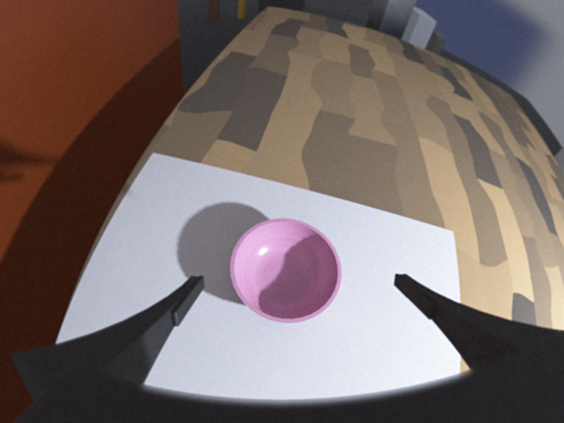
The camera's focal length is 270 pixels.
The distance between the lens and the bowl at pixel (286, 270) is 0.22 metres.
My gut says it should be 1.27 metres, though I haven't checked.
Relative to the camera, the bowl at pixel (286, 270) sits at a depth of 0.22 metres.
